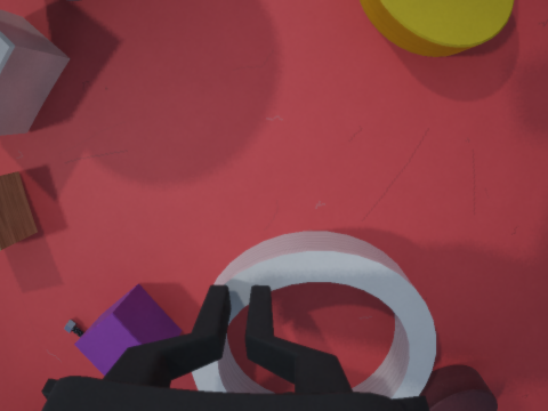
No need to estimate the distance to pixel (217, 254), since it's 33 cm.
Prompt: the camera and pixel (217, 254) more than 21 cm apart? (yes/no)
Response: yes

